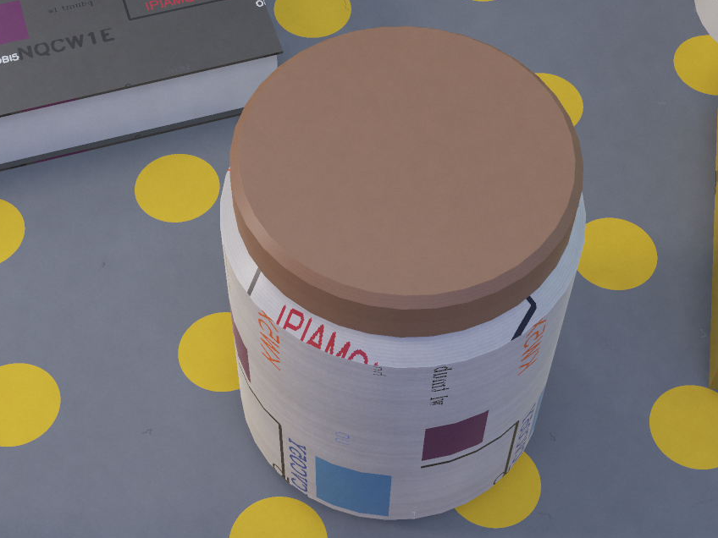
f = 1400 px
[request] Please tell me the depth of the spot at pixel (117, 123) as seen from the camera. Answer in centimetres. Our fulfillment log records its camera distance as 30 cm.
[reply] 30 cm
